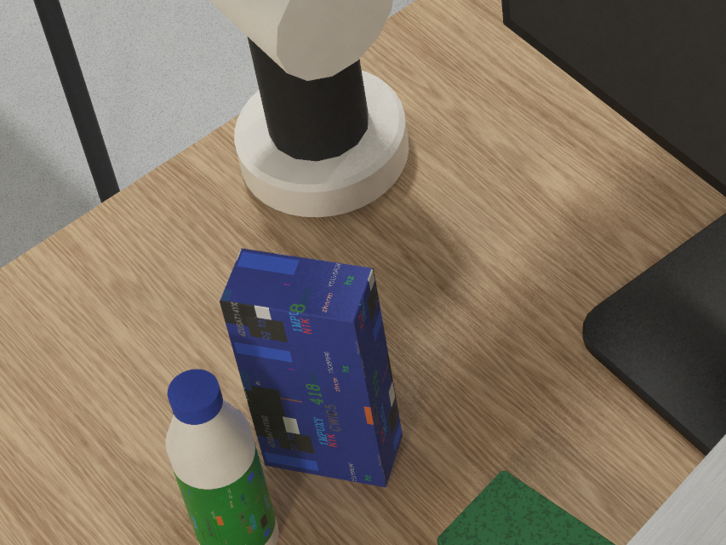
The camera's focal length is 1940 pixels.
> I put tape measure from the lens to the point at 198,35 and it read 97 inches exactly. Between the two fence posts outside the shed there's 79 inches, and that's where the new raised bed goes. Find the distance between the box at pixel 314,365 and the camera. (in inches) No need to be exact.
Roughly 41 inches.
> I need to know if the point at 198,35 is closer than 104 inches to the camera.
Yes.
